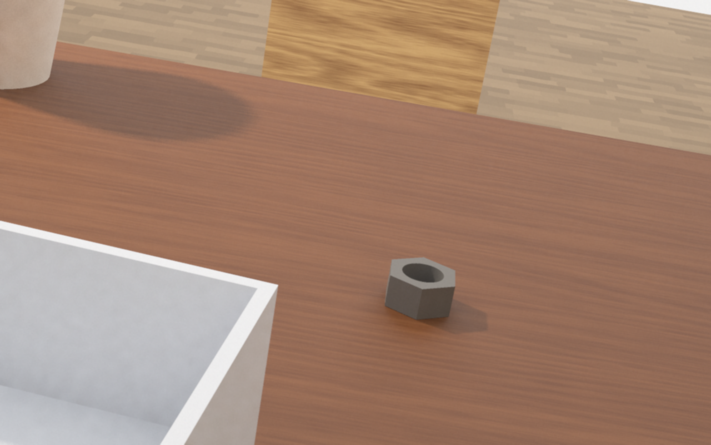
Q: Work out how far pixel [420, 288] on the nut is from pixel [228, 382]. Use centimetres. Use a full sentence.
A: The Euclidean distance from pixel [420, 288] on the nut to pixel [228, 382] measures 16.9 cm.
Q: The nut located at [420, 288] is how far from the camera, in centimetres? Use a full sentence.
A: Seen from the camera, the nut located at [420, 288] lies at a depth of 49.1 cm.
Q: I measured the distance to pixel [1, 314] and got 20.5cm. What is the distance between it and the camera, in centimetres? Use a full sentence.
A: In camera coordinates, pixel [1, 314] has a depth of 20.5 cm.
